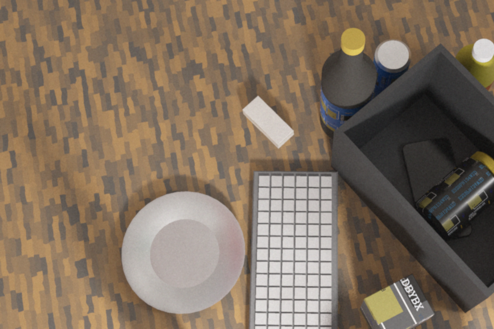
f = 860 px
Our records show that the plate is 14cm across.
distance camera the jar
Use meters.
0.94m
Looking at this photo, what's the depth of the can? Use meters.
0.94m
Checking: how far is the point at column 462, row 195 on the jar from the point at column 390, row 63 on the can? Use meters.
0.16m
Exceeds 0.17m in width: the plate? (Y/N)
N
